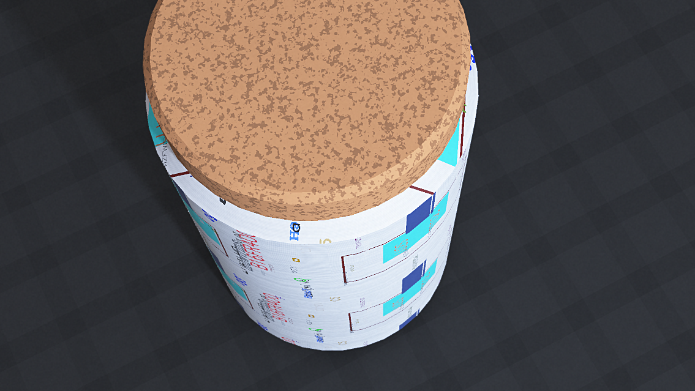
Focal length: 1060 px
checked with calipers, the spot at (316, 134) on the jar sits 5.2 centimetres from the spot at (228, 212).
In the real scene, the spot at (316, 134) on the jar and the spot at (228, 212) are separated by 5.2 centimetres, point to point.
